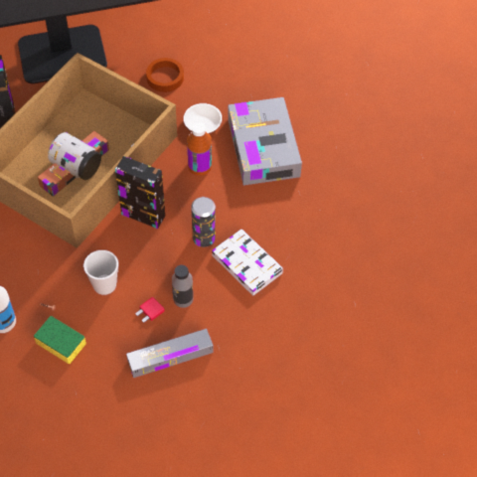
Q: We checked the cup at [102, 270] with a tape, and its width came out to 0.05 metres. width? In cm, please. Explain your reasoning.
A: Physical span ≈ 5.0 cm (as stated)
No estimate is needed, so the answer is 5.0 cm.
